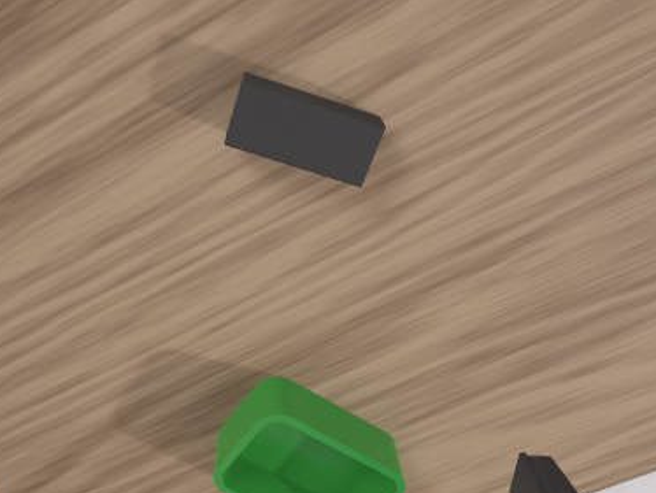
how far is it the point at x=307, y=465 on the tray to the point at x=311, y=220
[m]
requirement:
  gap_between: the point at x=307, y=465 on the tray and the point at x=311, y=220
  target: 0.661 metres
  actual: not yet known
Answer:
0.163
